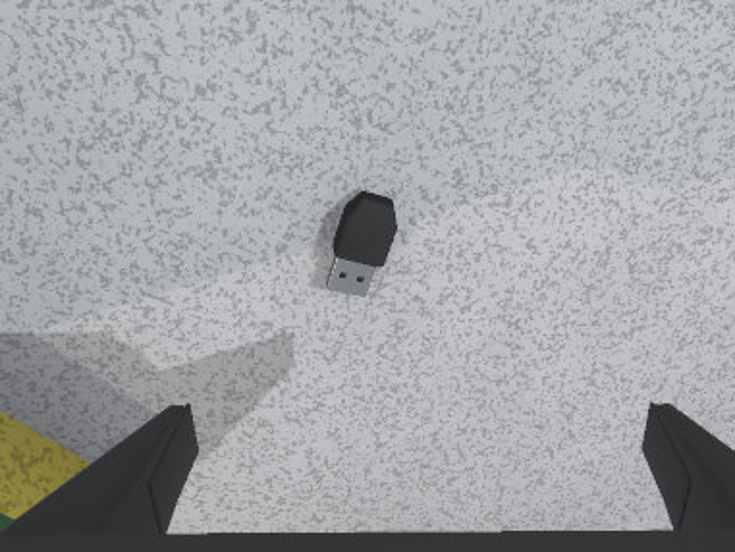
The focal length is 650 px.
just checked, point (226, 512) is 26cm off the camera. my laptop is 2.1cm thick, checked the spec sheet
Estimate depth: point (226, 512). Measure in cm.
26
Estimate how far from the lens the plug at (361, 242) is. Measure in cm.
19.5
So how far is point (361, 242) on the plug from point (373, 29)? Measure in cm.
6
